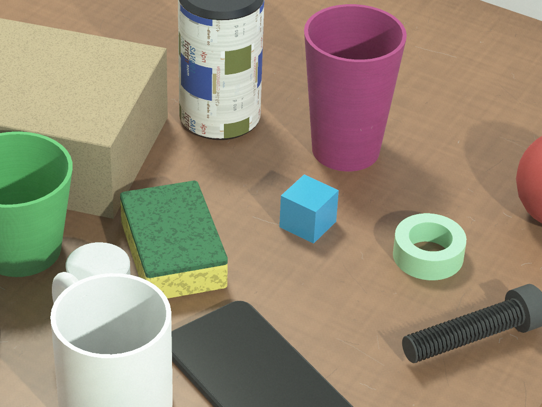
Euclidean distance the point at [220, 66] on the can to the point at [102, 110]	4 in
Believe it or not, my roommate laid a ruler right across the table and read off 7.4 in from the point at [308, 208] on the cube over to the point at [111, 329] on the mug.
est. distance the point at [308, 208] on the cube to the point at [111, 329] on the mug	7.4 in
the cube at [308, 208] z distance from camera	43.4 in
